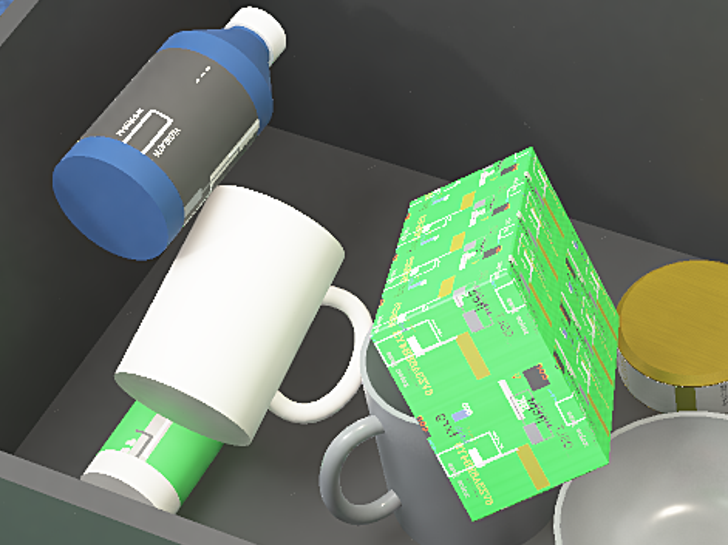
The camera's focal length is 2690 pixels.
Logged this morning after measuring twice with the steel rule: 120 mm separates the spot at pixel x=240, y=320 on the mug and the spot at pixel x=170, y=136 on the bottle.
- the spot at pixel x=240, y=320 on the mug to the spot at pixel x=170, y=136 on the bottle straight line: 120 mm.
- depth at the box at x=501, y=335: 1402 mm.
